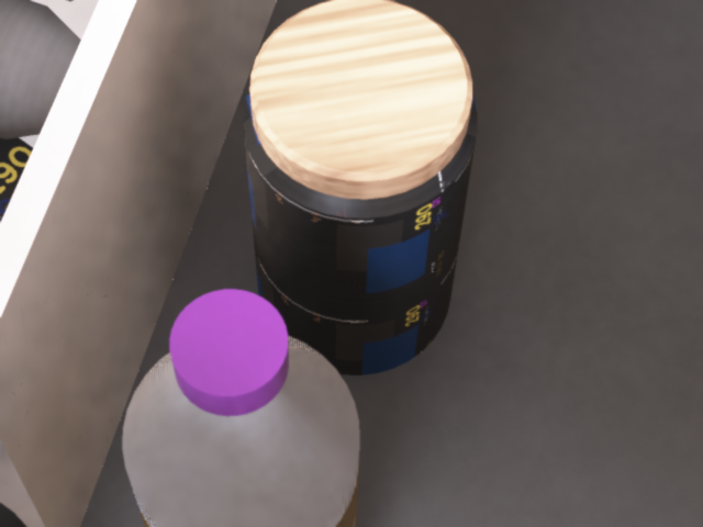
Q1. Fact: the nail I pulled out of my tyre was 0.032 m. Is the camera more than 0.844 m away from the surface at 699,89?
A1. No.

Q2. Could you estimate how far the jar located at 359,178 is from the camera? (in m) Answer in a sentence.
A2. It's about 0.478 m away.

